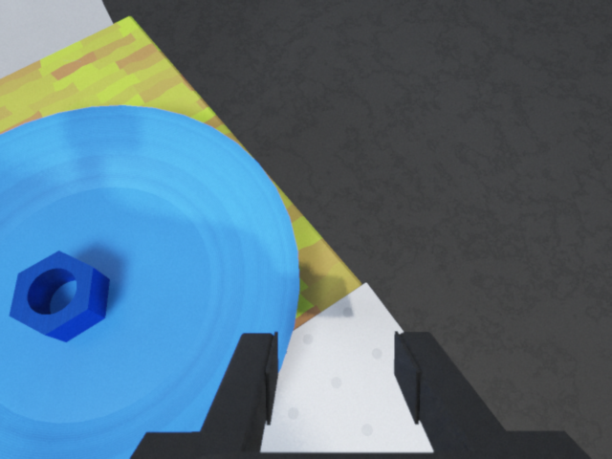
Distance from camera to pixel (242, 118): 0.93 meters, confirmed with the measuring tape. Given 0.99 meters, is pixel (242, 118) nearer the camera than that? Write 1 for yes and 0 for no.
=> 1
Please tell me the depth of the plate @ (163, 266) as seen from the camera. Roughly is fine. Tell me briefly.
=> The camera sees the plate @ (163, 266) at a depth of 0.21 meters.
